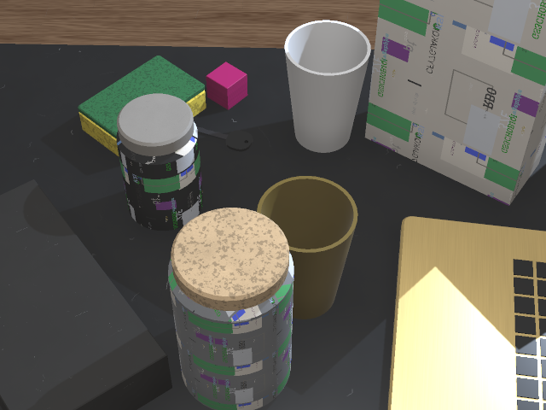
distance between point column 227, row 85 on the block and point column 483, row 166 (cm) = 25.5
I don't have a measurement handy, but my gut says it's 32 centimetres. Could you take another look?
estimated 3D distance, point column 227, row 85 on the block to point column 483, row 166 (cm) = 25.5
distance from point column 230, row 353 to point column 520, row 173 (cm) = 32.9
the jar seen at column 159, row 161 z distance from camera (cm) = 73.8
